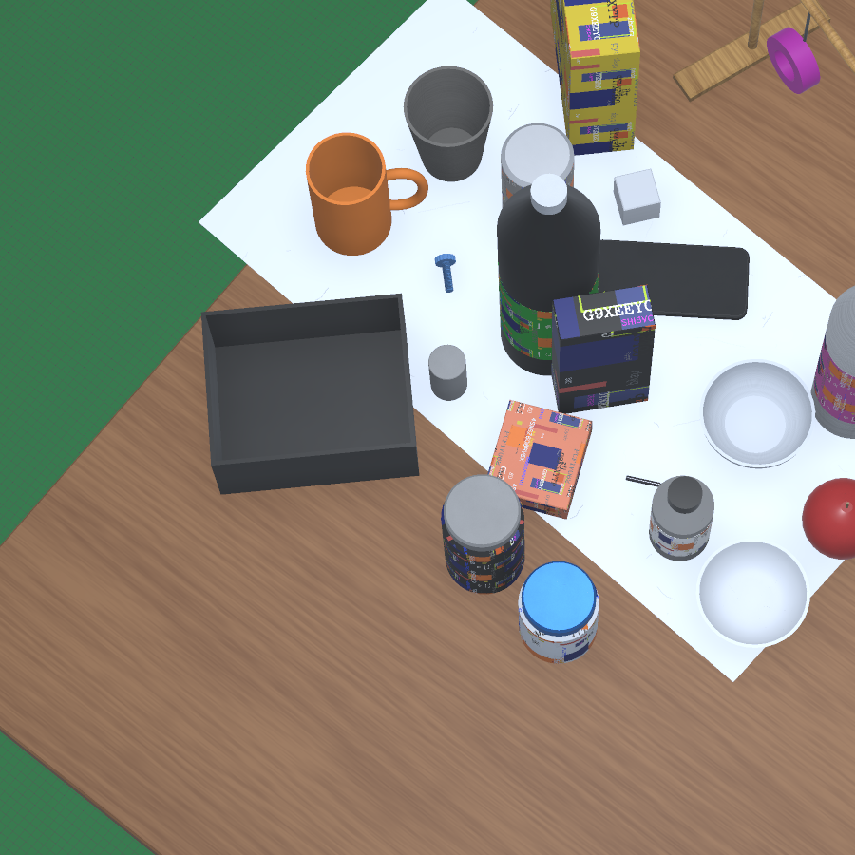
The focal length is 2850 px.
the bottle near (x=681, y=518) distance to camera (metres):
2.46
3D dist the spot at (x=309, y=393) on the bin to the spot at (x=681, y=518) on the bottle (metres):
0.38
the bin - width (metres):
0.19
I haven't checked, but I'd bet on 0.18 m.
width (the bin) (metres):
0.19
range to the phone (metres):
2.63
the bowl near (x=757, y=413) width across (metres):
0.1
